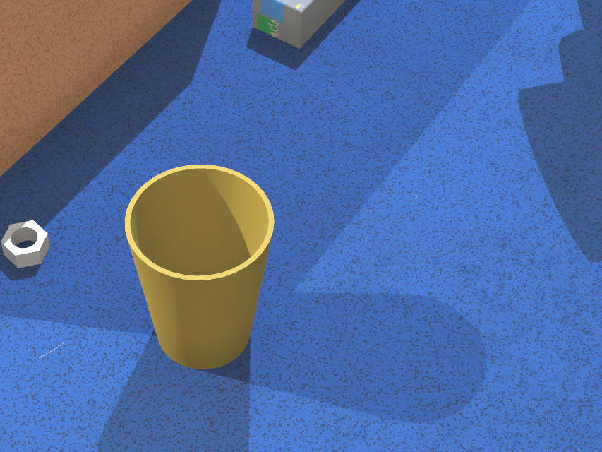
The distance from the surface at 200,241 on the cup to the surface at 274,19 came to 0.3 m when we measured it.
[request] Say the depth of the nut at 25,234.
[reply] About 1.02 m
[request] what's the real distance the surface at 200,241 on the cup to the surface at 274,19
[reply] 0.3 m
